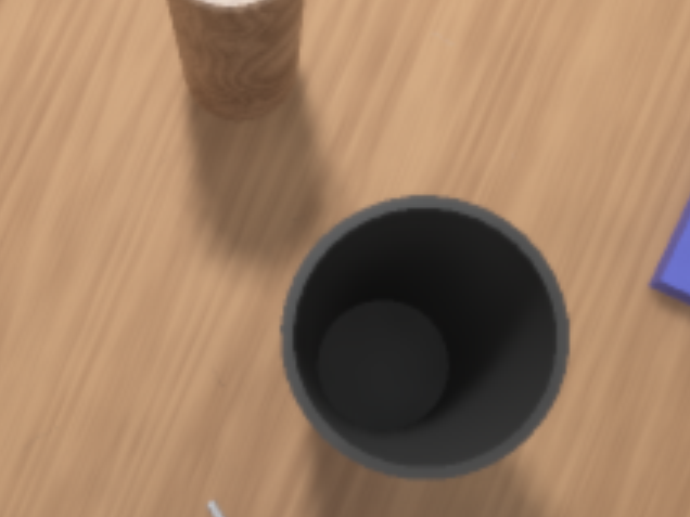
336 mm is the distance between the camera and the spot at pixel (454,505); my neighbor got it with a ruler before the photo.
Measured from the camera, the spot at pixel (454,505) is 336 mm away.
